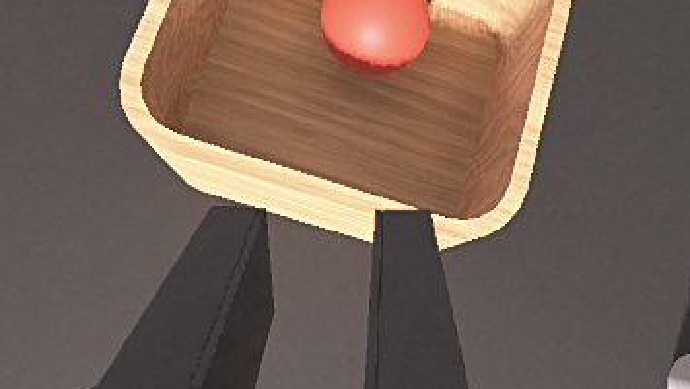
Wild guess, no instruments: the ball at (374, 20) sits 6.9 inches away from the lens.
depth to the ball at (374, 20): 9 inches
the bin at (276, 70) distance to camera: 10.5 inches
